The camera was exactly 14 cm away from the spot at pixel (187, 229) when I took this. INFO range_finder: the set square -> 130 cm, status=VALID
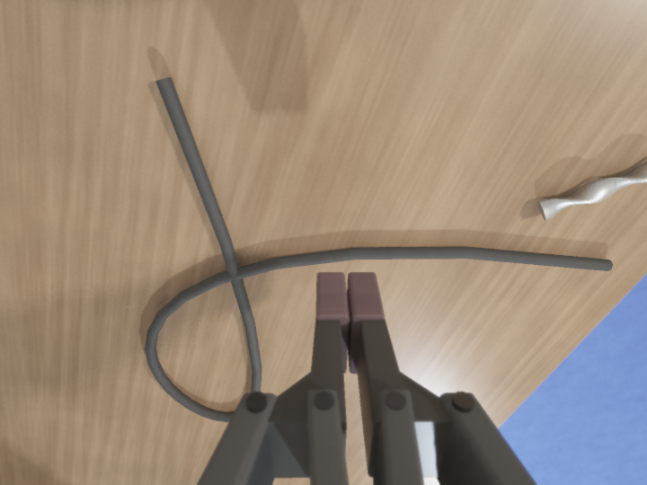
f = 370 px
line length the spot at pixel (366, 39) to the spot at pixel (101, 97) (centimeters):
8.4
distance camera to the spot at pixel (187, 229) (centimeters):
14
